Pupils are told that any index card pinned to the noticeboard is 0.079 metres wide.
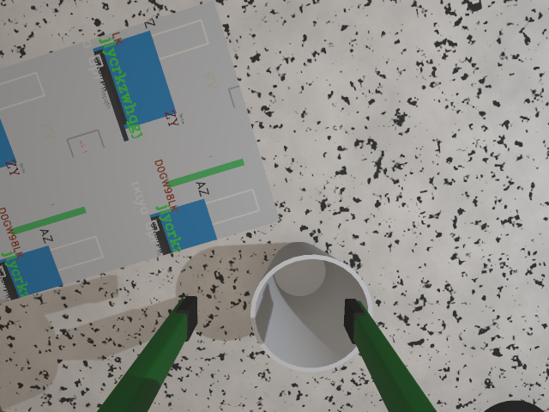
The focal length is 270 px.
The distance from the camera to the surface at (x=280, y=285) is 0.267 metres.
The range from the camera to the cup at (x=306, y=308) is 0.247 metres.
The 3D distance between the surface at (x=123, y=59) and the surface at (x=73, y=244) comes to 0.182 metres.
